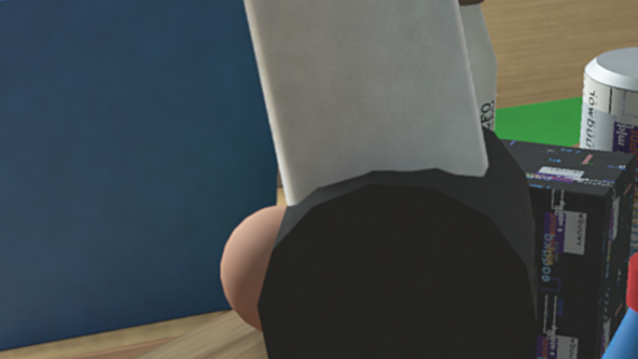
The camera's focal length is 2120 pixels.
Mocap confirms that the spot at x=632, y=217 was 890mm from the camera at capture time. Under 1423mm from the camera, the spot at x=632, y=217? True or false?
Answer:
true
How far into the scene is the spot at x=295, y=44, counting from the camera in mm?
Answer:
592mm
